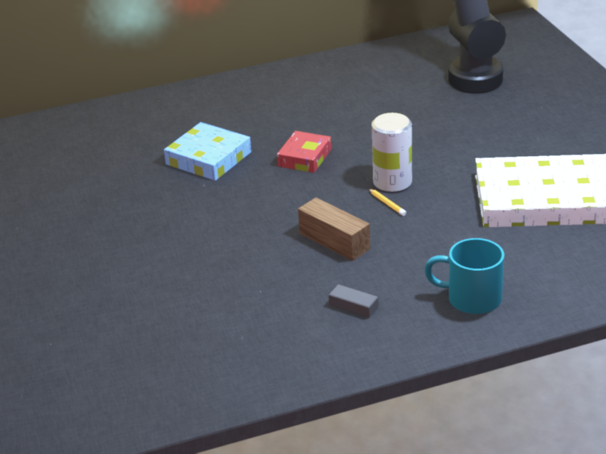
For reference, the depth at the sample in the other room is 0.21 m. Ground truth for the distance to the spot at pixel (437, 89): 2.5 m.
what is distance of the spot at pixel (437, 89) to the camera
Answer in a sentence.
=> The answer is 2.5 m.
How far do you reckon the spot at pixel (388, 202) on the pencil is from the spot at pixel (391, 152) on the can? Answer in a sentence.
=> It comes to 0.08 m.
